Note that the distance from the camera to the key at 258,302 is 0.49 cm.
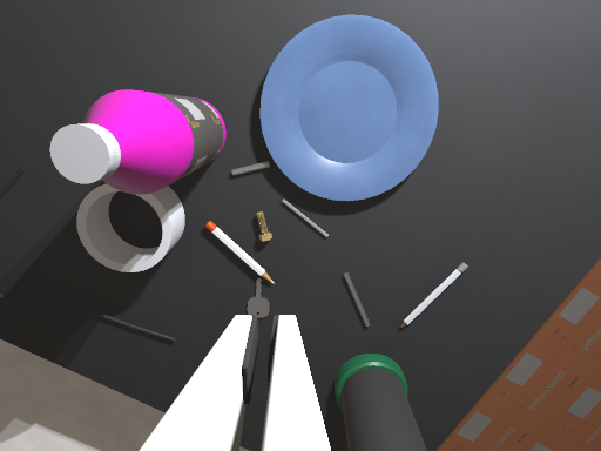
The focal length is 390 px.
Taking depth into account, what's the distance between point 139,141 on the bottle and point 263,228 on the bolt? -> 21 cm.
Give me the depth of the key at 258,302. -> About 46 cm, going by the photo. Is 0.49 cm a typo?
